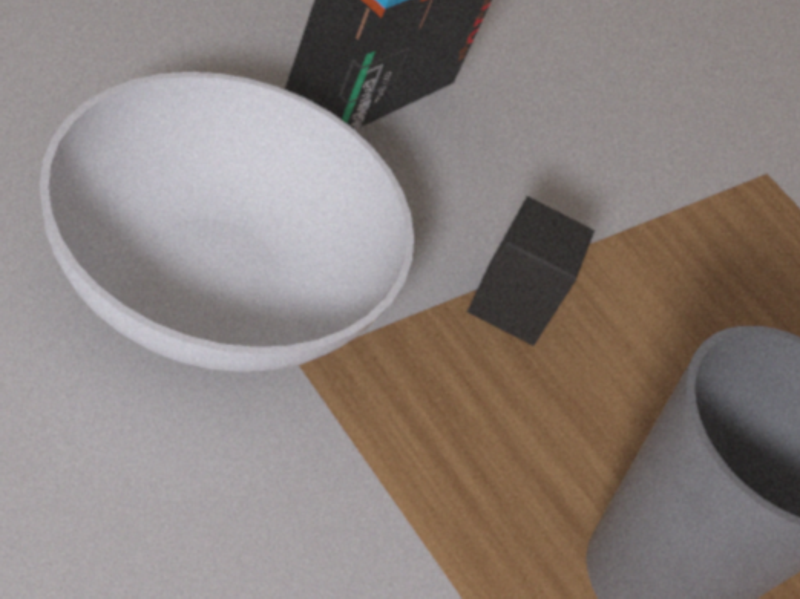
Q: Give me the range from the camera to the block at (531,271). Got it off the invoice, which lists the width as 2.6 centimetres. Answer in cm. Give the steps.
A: Actual span ~ 2.6 cm (as stated)
Opposite edges: (496, 253), (568, 290)
Span in pixels = sqrt((568 - 496)**2 + (290 - 253)**2) = 81 px
Focal length ~ 1270 px
Depth = focal length * actual span / span in pixels = 1270 * 2.6 / 81 = 40.8 cm
